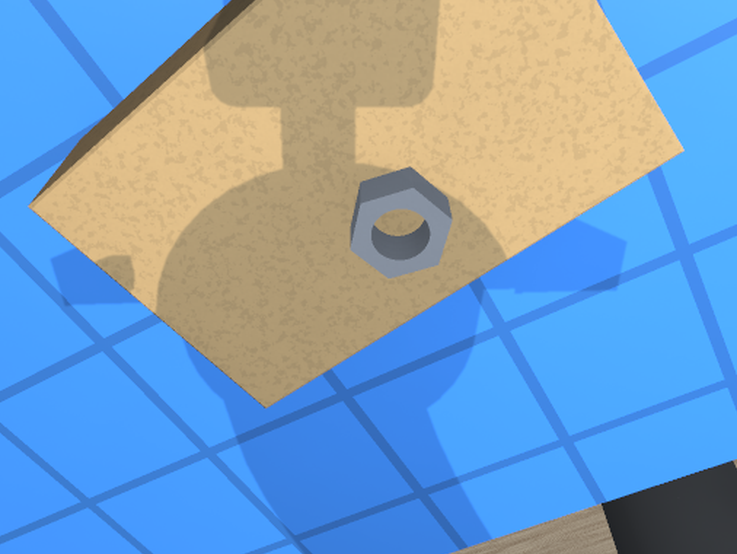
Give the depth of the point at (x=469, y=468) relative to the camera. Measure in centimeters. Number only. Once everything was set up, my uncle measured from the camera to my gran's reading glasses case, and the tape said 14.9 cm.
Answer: 26.4
